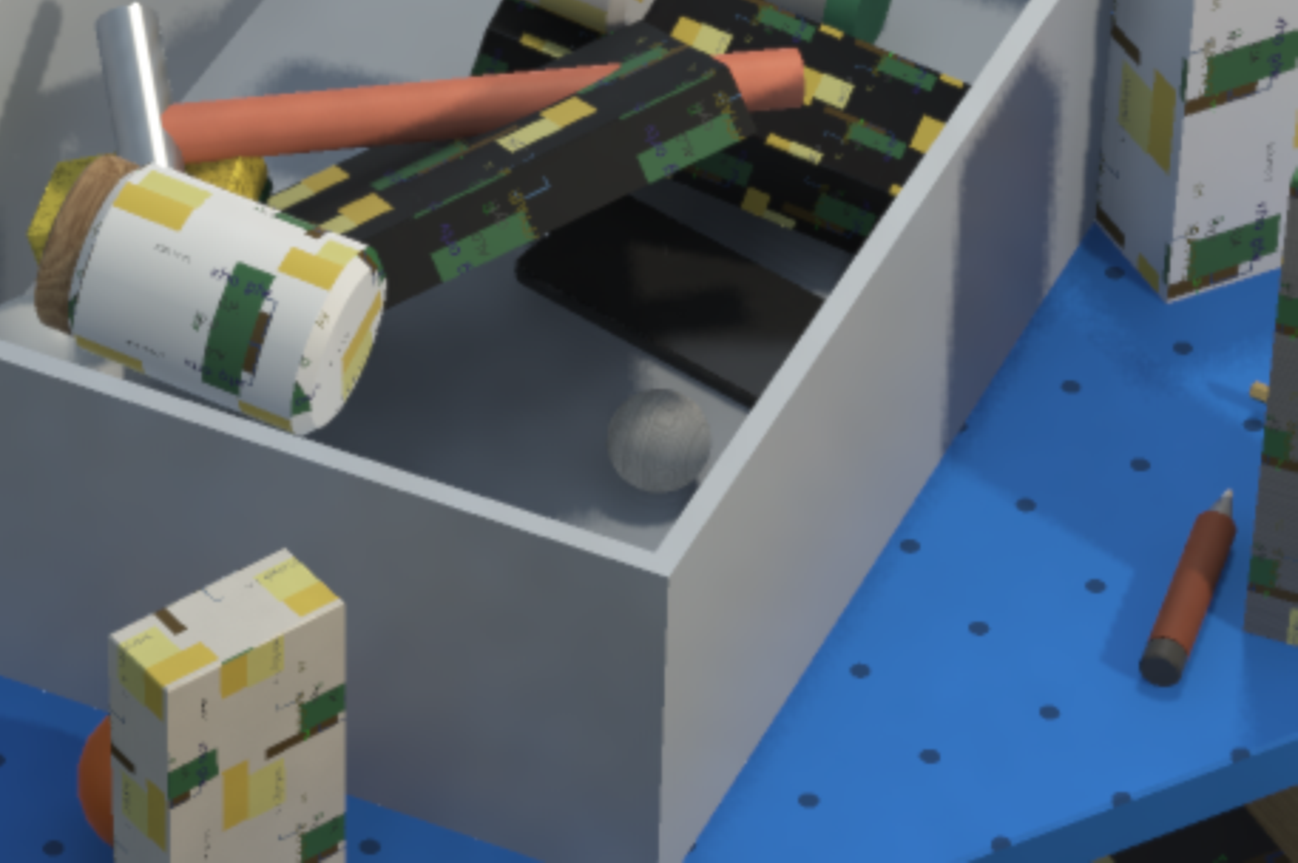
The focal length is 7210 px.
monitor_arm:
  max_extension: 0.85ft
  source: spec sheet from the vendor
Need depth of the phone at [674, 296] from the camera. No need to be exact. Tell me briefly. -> 10ft.
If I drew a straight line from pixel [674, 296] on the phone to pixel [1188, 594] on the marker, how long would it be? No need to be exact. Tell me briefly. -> Just about 1ft.
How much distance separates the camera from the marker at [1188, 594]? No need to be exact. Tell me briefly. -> Its depth is about 10ft.
